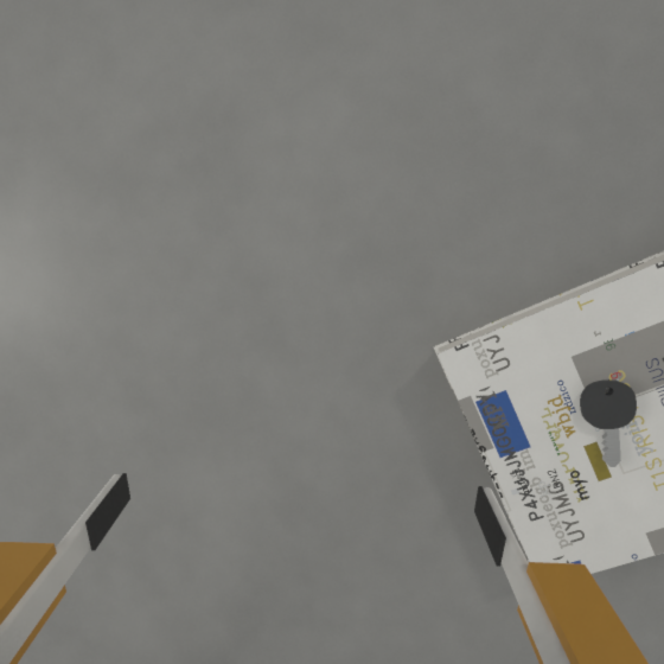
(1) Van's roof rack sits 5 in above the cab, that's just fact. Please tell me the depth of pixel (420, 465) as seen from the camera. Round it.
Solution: 9 in
